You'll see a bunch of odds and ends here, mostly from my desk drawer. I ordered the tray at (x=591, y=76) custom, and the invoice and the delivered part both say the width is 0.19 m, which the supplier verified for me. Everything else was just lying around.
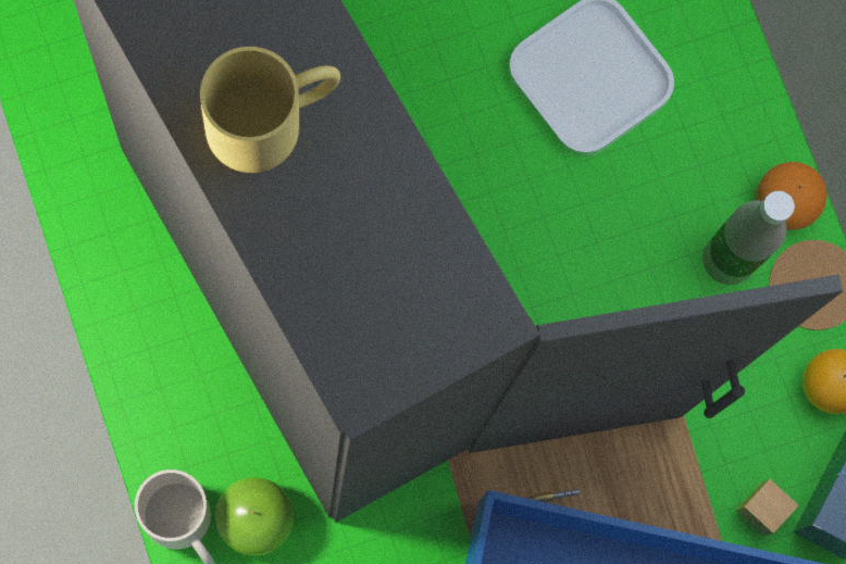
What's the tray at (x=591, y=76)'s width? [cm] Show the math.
Actual span = 19.0 cm (from the question)
No estimate is needed, so the answer is 19.0 cm.
